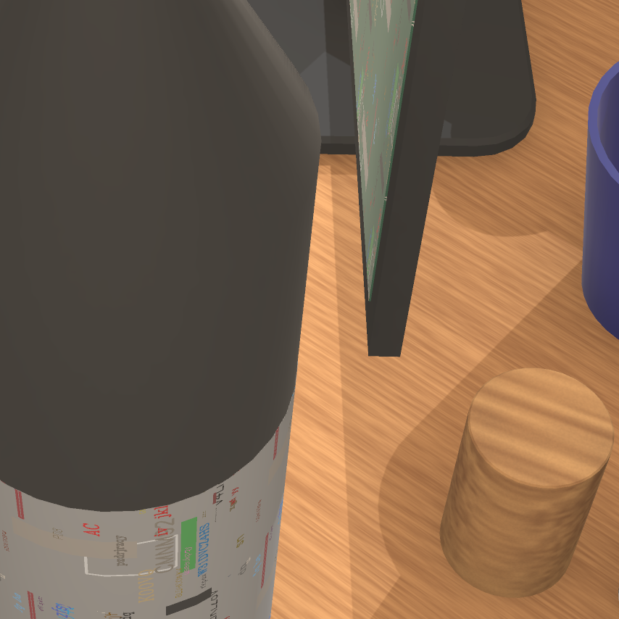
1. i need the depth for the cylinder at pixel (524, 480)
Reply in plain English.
The camera is 19.8 inches from the cylinder at pixel (524, 480).
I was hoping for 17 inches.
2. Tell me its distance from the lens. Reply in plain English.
It's 19.8 inches away.
